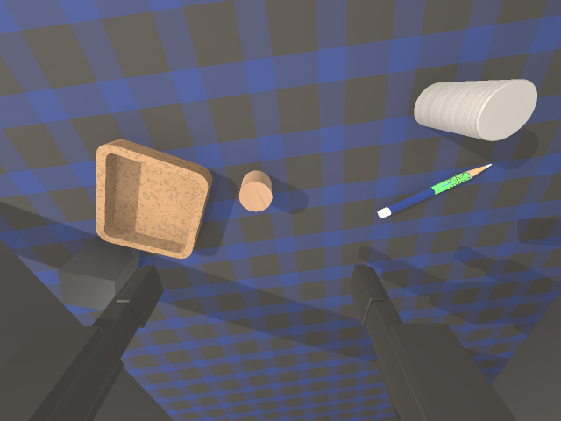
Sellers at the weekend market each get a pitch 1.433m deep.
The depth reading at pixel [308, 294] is 0.297m.
